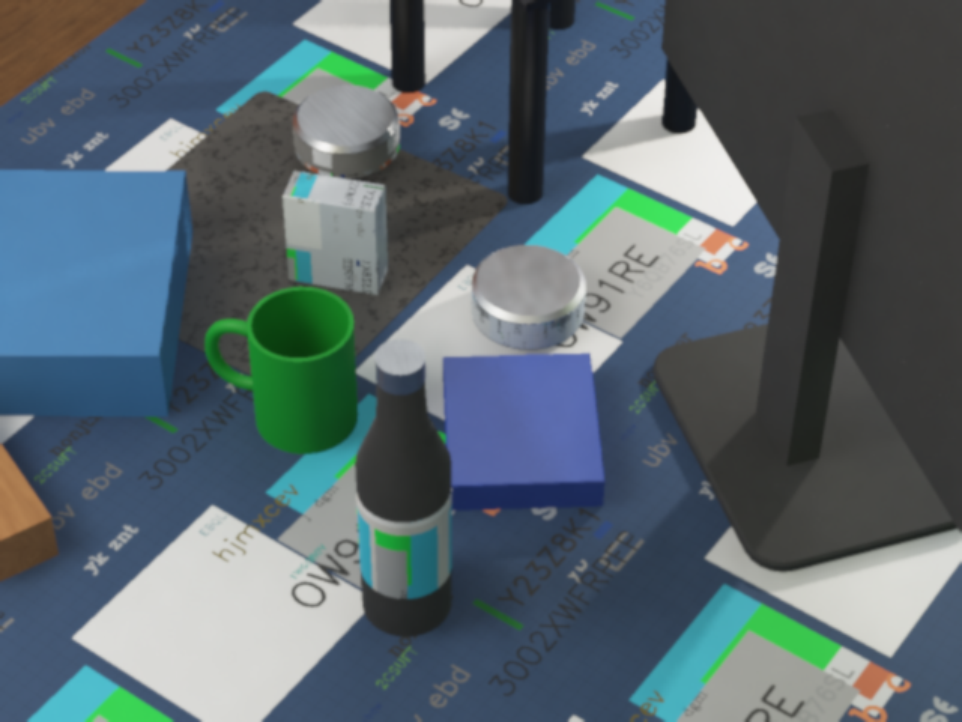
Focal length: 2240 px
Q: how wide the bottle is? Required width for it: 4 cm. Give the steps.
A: Depth: about 138.7 cm
Endpoints: (356, 489), (450, 485)
Apparent size = sqrt((450 - 356)^2 + (489 - 485)^2) = 94 px
Real size = depth * apparent size / focal length = 138.7 * 94 / 2240 = 5.8 cm
